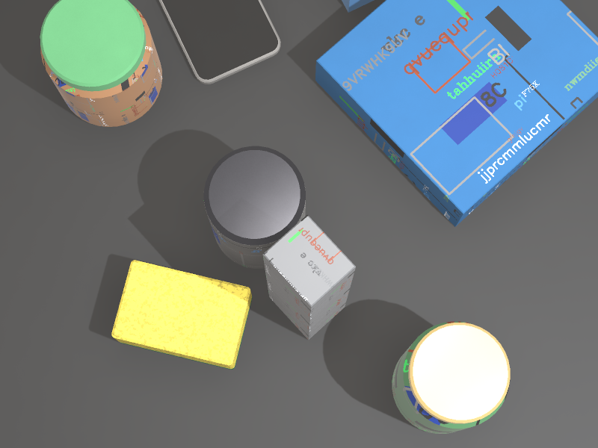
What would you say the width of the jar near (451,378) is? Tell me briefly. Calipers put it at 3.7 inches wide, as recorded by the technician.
The answer is 3.7 inches.
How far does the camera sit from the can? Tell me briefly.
44.1 inches from the camera.
